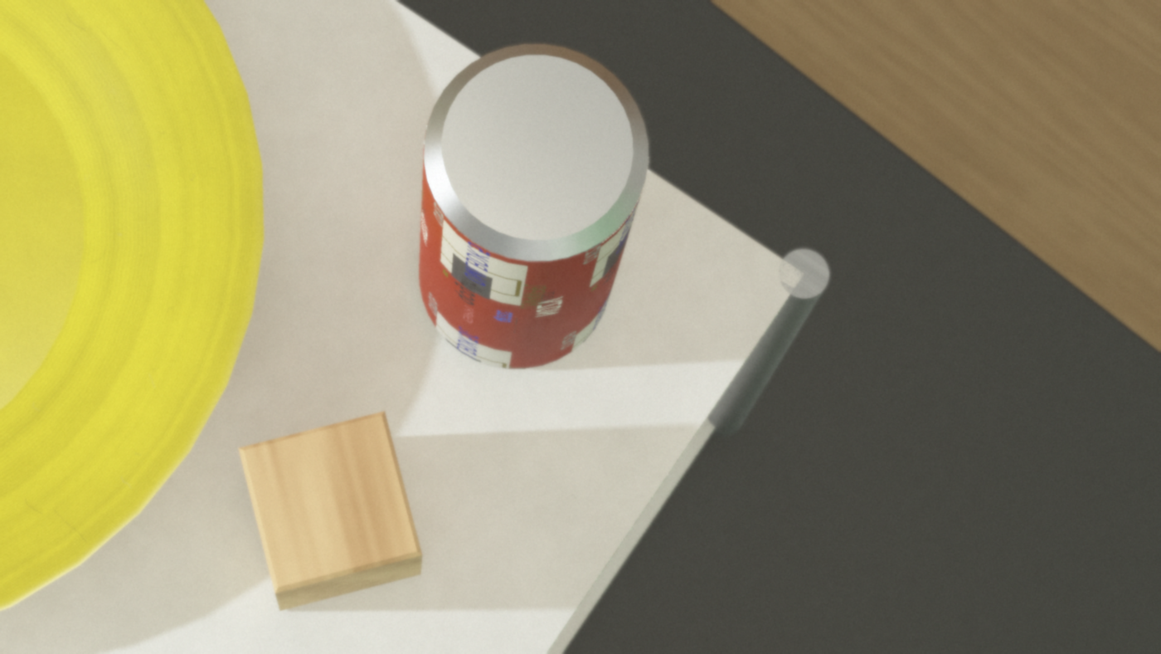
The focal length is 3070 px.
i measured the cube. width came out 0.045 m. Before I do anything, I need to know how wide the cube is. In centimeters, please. 4.5 centimeters
